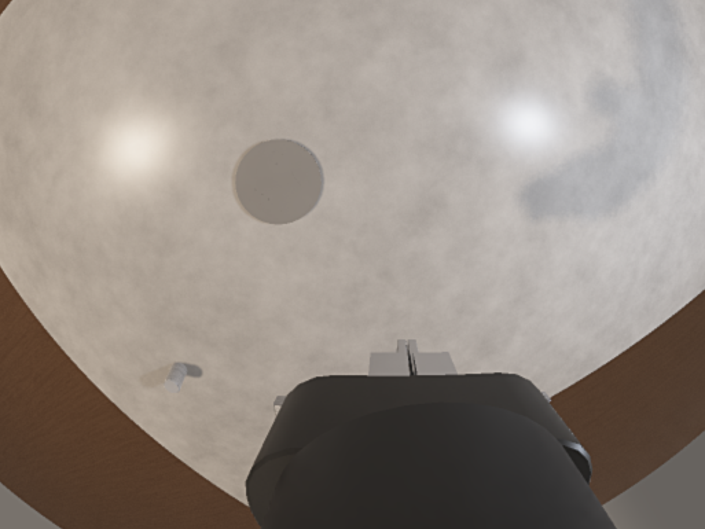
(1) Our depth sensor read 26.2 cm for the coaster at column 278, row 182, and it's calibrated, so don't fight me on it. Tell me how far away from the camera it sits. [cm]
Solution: 26.2
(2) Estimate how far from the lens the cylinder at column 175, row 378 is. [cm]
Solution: 30.9
